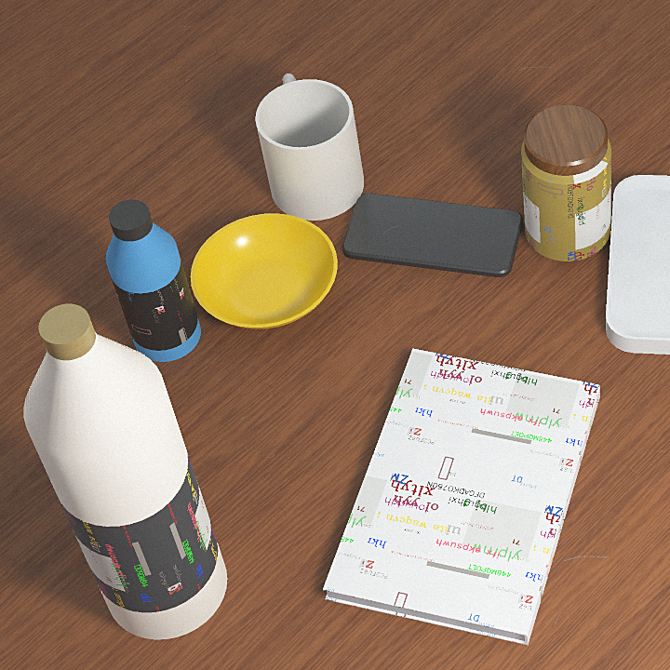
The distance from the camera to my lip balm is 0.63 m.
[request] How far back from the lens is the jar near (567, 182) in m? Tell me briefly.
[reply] 1.38 m.
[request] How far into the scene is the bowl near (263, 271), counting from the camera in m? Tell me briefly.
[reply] 1.46 m, roughly.
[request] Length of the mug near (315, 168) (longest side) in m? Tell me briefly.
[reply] About 0.12 m.
